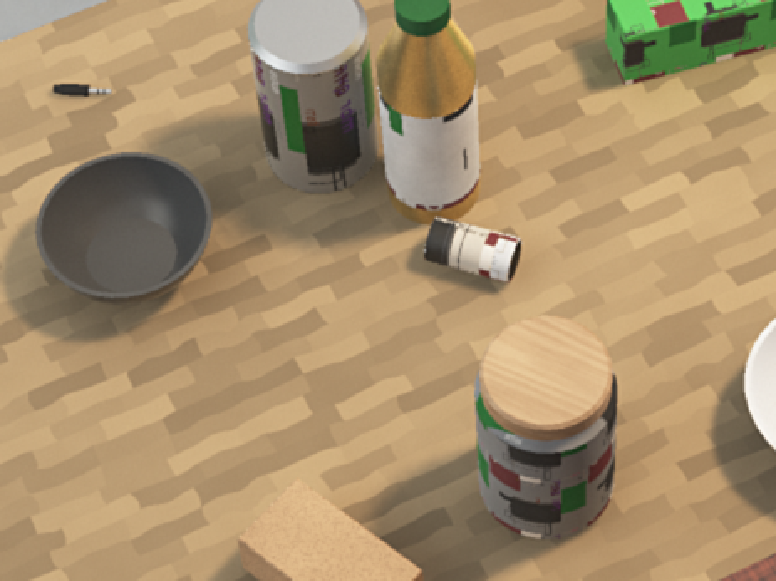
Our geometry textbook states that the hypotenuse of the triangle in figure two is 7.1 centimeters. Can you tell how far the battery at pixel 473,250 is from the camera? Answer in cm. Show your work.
Physical span ≈ 2.4 cm
Edges: (467, 269), (478, 227)
Span in pixels = √((478 − 467)² + (269 − 227)²) = 43 px
Focal length ≈ 2680 px
Depth = focal length × physical span / span in pixels = 2680 × 2.4 / 43 = 149.6 cm
